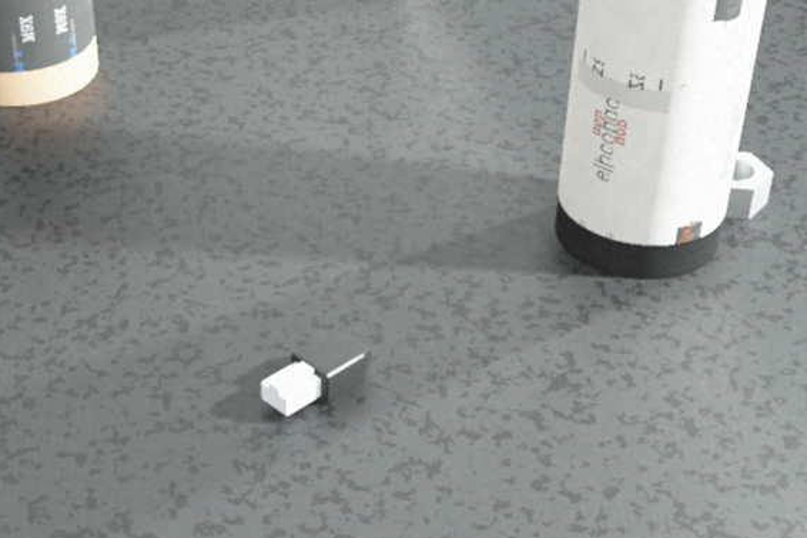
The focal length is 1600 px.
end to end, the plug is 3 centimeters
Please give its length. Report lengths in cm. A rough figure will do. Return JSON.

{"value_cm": 3}

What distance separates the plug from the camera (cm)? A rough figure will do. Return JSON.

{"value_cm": 40}

